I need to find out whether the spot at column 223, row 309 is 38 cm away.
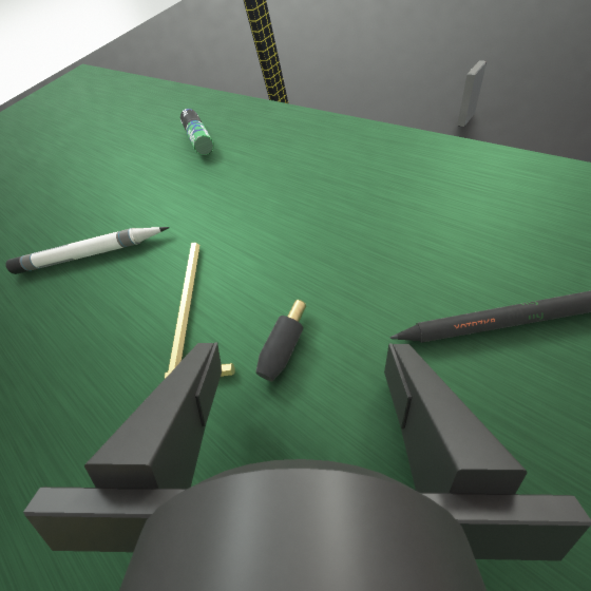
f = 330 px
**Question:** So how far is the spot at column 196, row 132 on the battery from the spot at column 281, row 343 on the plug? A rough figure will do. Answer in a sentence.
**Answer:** Taking depth into account, the spot at column 196, row 132 on the battery and the spot at column 281, row 343 on the plug are 18 cm apart.

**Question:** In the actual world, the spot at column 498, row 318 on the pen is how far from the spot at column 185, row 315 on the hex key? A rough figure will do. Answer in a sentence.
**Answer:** A straight line from the spot at column 498, row 318 on the pen to the spot at column 185, row 315 on the hex key would be 13 cm long.

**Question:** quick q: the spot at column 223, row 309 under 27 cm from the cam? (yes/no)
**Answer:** yes

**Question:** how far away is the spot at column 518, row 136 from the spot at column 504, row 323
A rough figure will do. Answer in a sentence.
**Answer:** The Euclidean distance from the spot at column 504, row 323 to the spot at column 518, row 136 measures 178 cm.

